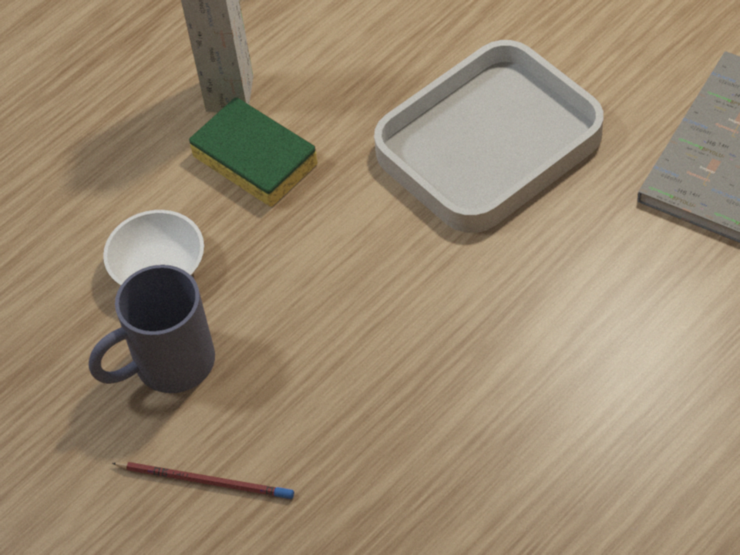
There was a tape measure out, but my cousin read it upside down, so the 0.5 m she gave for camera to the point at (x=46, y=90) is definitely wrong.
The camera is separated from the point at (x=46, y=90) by 1.6 m.
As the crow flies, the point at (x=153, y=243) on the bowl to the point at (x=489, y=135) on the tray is 0.3 m.
